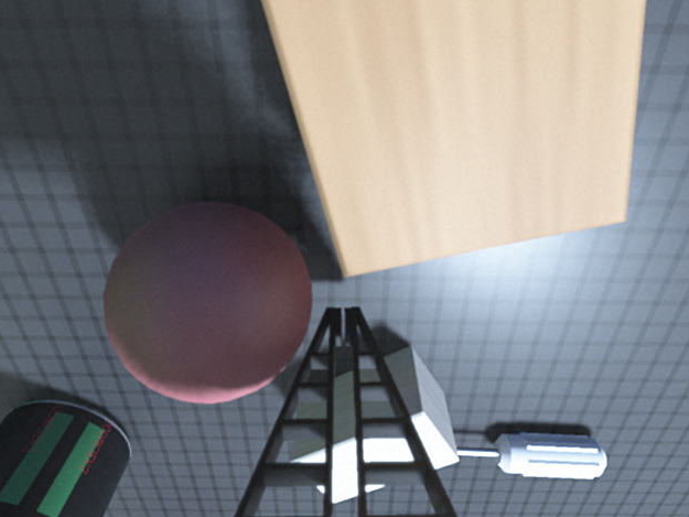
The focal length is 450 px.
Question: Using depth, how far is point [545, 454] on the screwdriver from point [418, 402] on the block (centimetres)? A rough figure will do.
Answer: Roughly 8 cm.

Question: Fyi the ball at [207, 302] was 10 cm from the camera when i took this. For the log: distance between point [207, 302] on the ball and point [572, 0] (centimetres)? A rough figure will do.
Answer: Roughly 9 cm.

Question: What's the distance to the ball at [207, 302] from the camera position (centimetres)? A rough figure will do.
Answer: 10 cm.

